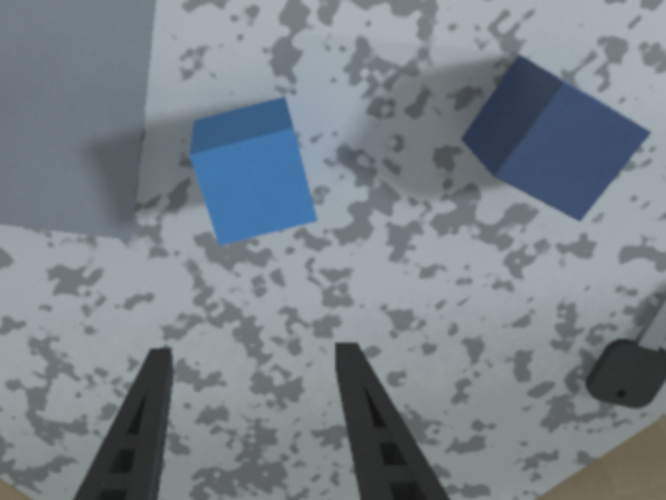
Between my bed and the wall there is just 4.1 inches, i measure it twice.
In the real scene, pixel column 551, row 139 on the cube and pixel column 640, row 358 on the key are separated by 4 inches, point to point.
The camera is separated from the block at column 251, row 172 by 8 inches.
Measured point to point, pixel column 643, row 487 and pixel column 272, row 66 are 9 inches apart.
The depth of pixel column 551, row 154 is 8 inches.
